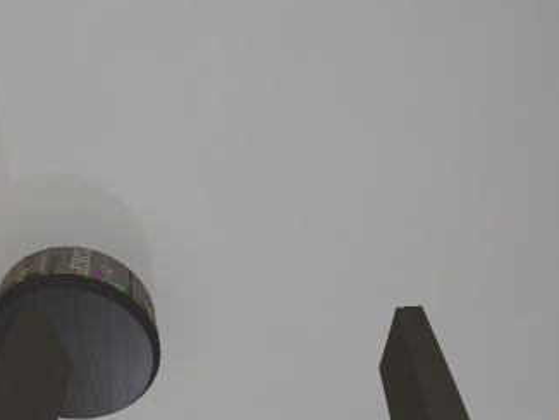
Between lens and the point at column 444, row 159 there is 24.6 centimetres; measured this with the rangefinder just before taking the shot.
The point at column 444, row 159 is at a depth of 24.6 centimetres.
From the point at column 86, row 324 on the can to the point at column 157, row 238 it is 5.4 centimetres.
